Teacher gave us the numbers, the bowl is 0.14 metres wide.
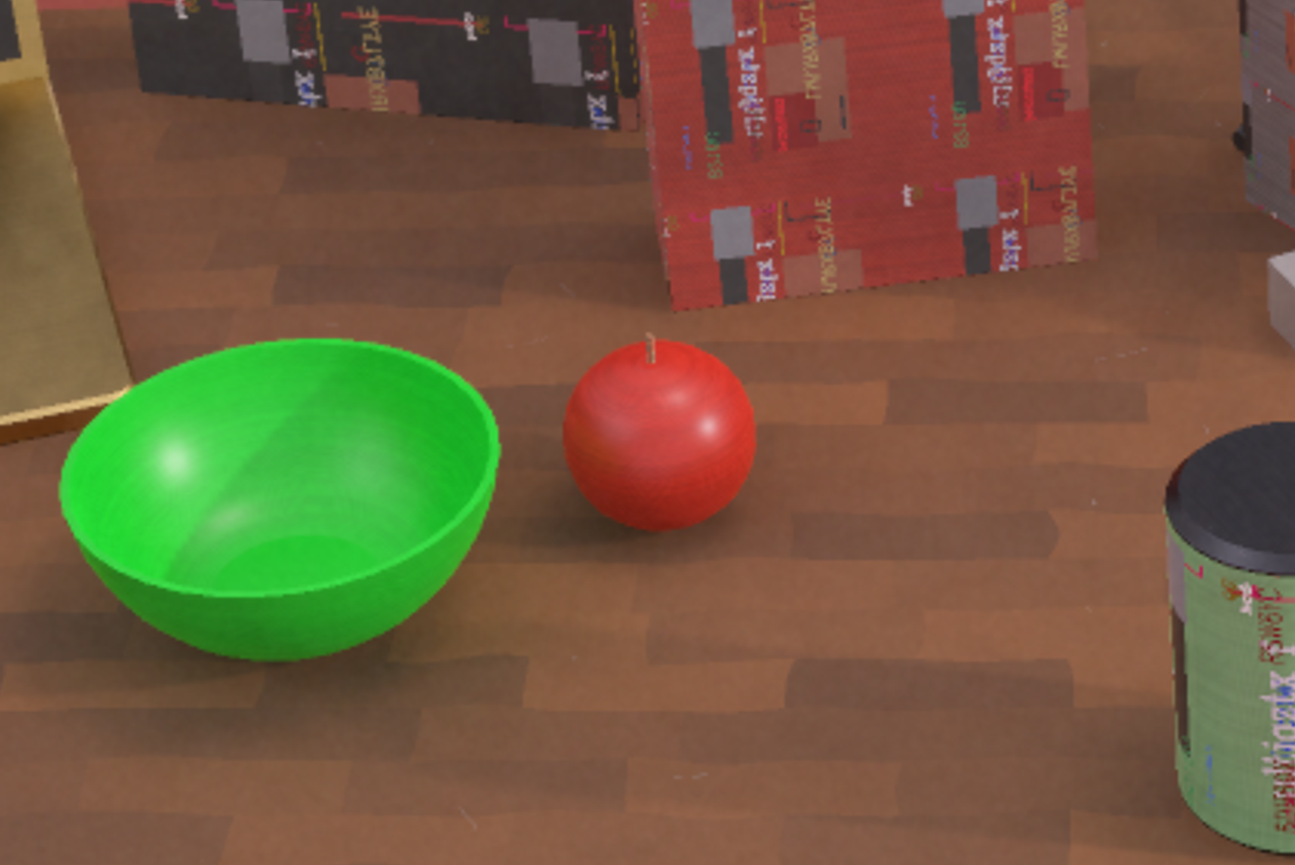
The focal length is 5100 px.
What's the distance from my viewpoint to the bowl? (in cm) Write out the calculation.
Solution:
Real span = 14.0 cm (as stated)
Endpoints: (63, 500), (487, 500)
Span in the image = 487 - 63 = 424 px
Distance = focal length * real span / span in the image = 5100 * 14.0 / 424 = 168.4 cm
